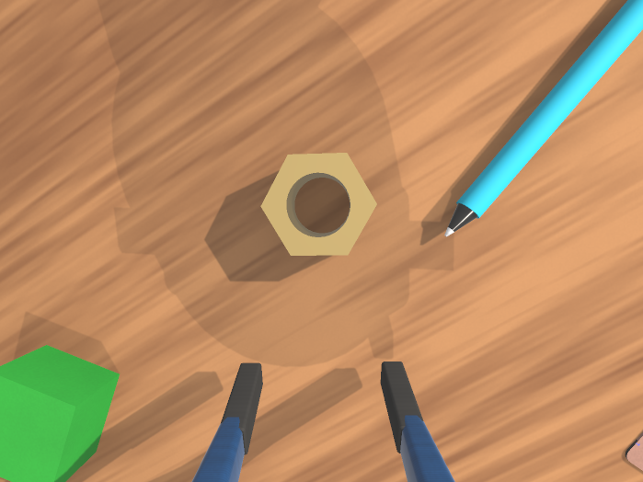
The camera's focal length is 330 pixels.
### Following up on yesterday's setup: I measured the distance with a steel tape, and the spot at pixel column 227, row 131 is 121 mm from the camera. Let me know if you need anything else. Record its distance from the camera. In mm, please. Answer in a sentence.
Seen from the camera, the spot at pixel column 227, row 131 lies at a depth of 121 mm.

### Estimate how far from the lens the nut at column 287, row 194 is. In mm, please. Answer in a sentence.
The camera sees the nut at column 287, row 194 at a depth of 105 mm.

